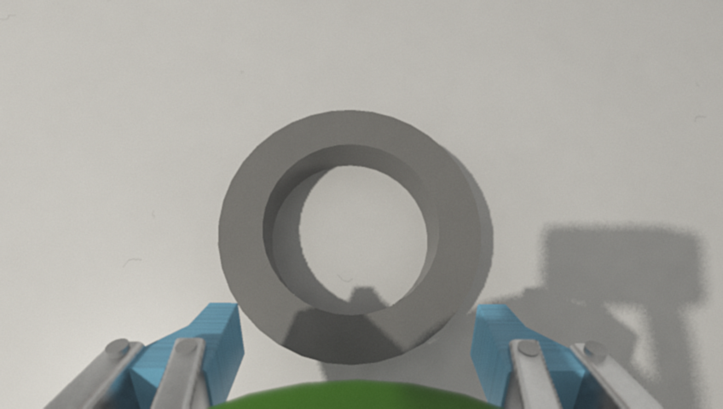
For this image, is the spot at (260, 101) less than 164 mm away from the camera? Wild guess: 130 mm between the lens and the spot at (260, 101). No.
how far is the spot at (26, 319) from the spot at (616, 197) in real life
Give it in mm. Roughly 289 mm.
